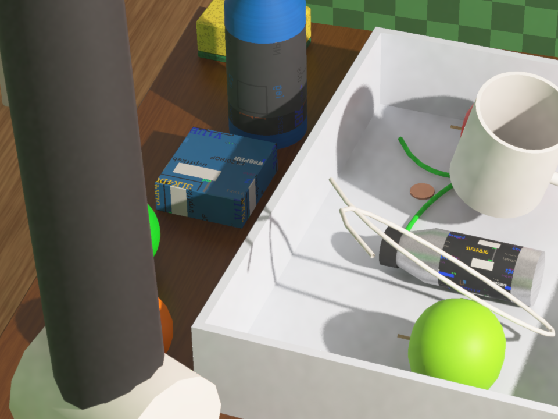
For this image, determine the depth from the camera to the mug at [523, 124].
1.53 m
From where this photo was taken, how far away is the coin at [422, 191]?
1.6 m
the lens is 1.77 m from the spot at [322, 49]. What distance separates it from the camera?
1.77 m
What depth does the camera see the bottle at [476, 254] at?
1.47 m
